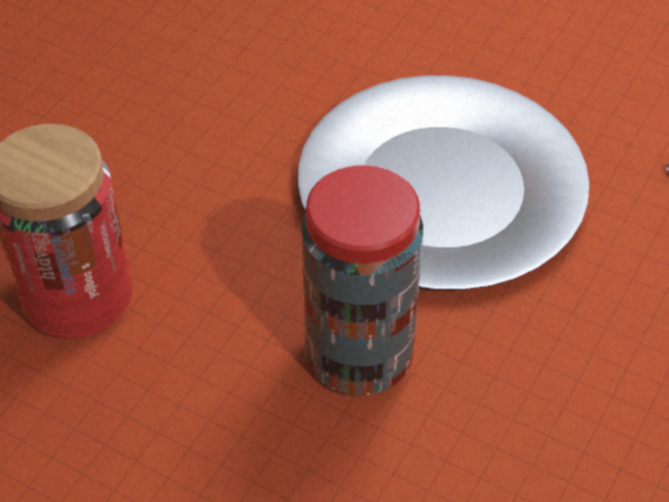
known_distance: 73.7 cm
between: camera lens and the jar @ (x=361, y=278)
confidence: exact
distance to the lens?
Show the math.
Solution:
Distance from the camera = 73.7 cm, as given
Answer: 73.7 cm
